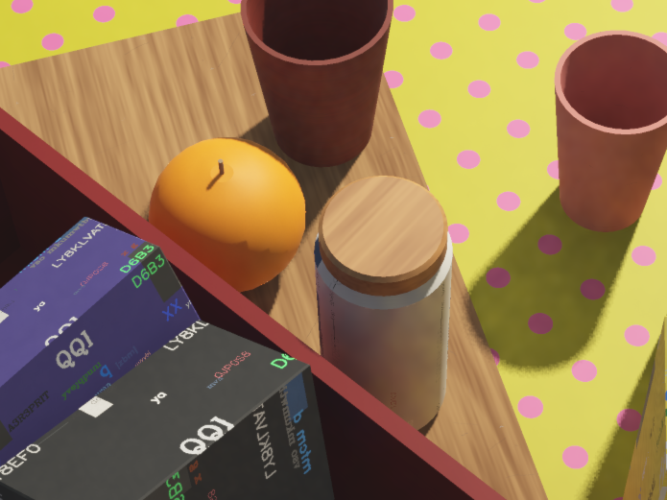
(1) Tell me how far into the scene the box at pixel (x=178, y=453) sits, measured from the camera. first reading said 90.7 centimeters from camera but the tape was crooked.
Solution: 73.8 centimeters.
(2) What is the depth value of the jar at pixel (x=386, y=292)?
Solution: 83.3 centimeters.
